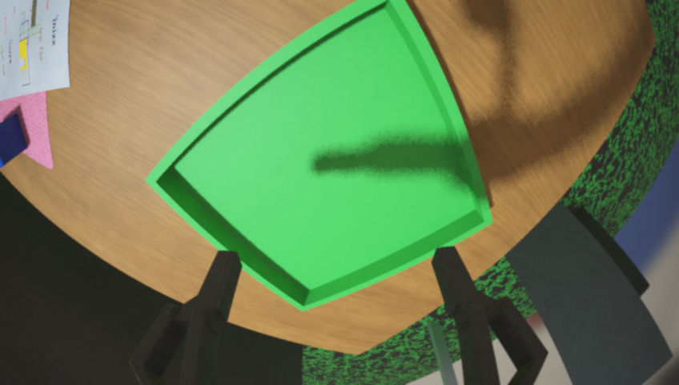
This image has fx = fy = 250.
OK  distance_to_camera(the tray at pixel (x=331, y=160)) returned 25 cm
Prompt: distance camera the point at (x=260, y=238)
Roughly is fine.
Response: About 30 cm

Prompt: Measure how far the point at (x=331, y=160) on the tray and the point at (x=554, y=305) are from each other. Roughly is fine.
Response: About 242 cm

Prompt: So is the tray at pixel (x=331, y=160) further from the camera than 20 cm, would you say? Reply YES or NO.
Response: YES

